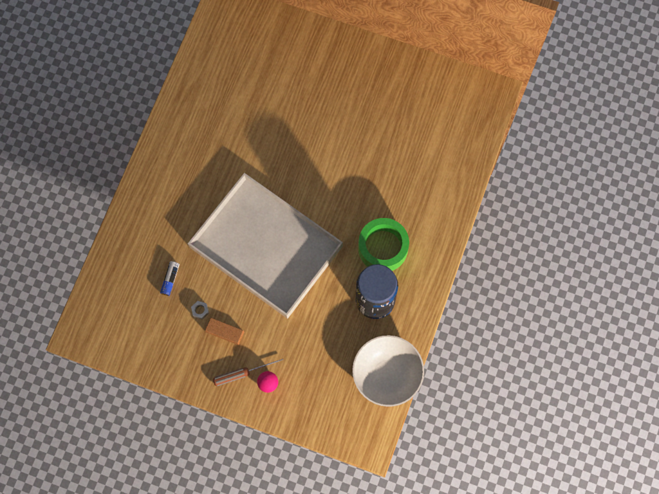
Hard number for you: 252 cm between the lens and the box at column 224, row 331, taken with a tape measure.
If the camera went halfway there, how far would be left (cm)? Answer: It works out to 126 cm.
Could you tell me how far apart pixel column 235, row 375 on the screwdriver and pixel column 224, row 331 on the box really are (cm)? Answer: I get 10 cm.
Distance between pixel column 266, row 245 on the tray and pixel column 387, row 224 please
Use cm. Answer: I get 29 cm.
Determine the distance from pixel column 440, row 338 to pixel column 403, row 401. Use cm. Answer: 80 cm
